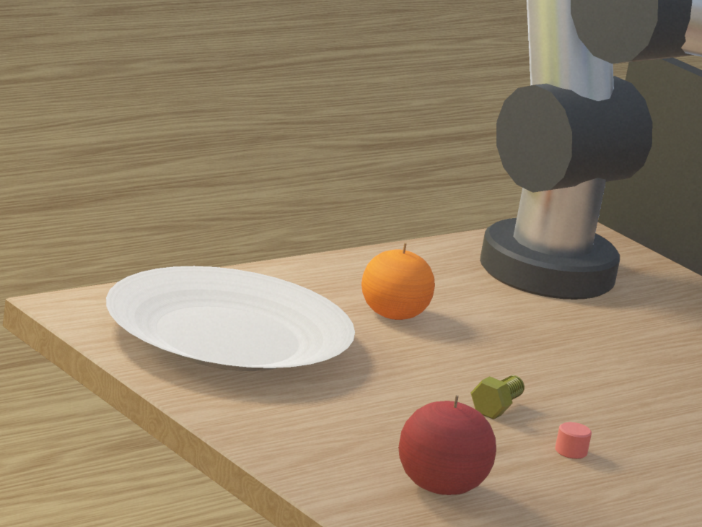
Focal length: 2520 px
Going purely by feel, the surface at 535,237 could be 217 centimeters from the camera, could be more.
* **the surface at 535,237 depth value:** 249 centimeters
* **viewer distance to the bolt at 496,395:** 217 centimeters
